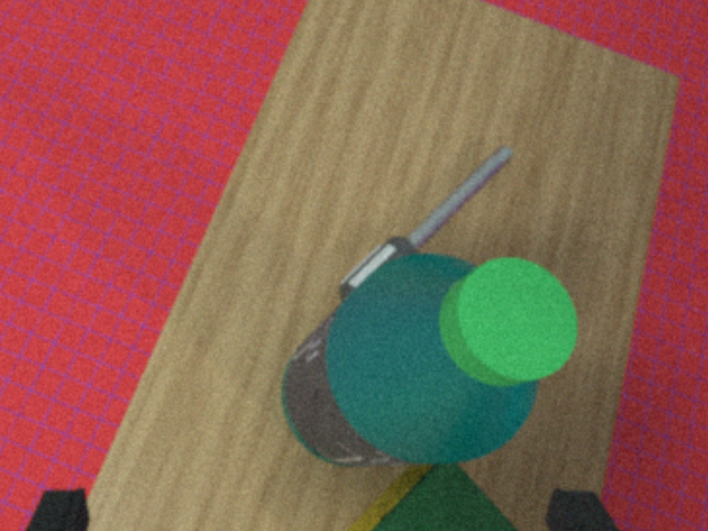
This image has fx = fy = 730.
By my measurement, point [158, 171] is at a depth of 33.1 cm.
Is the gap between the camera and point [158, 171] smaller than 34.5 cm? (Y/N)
Y
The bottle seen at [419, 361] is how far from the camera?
Roughly 18.6 cm
